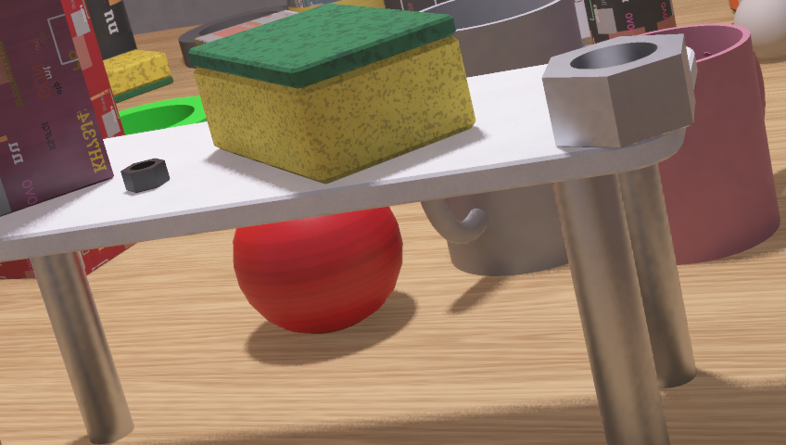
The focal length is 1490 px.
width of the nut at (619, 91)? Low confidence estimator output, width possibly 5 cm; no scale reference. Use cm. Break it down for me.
Distance ~ 41.0 cm
Edges: (548, 107), (691, 77)
Span in pixels = sqrt((691 - 548)**2 + (107 - 77)**2) = 146 px
Real span = distance * span in pixels / focal length = 41.0 * 146 / 1490 = 4.0 cm
